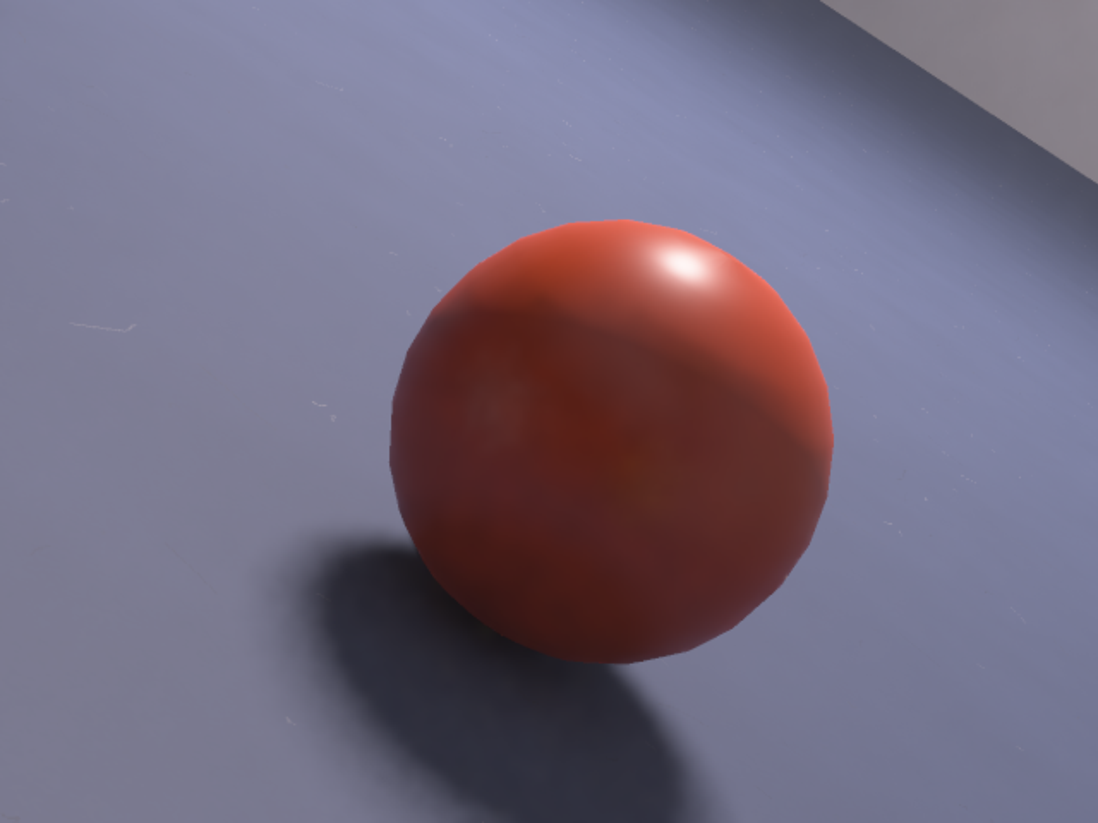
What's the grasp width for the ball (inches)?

About 2.1 in.

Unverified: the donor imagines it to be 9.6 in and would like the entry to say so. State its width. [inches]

About 2.1 in.

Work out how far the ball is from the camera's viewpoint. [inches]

About 9 in.

